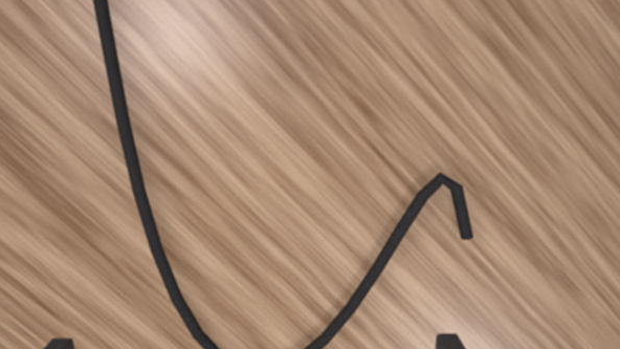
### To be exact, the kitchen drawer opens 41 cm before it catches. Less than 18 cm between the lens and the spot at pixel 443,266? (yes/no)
Yes

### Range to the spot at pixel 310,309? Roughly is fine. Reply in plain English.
Measured from the camera, the spot at pixel 310,309 is 16 cm away.

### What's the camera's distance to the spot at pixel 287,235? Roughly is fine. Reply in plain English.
In camera coordinates, the spot at pixel 287,235 has a depth of 15 cm.

